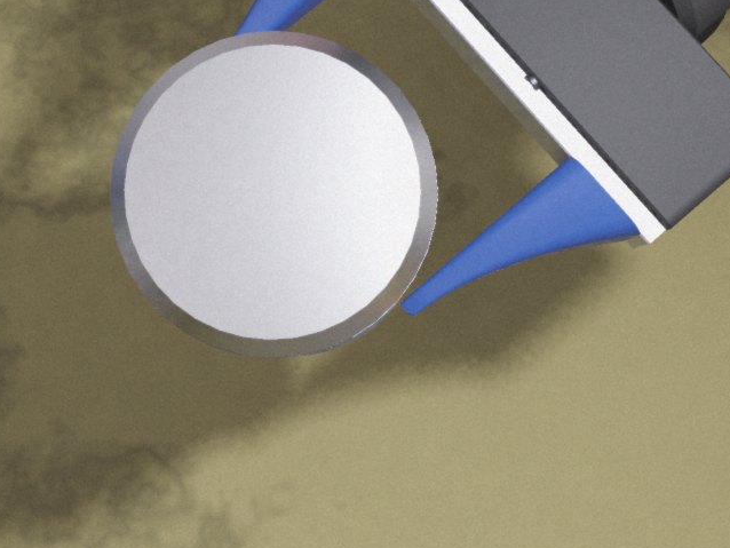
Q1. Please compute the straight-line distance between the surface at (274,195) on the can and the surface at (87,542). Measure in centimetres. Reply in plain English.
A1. About 28.3 cm.

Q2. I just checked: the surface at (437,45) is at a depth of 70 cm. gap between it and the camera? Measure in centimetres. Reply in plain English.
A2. 70 cm from the camera.

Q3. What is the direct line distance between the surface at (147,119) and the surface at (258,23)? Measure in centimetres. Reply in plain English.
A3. Straight line: 6.3 cm.

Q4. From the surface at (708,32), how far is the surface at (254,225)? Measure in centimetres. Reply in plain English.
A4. 41.8 cm

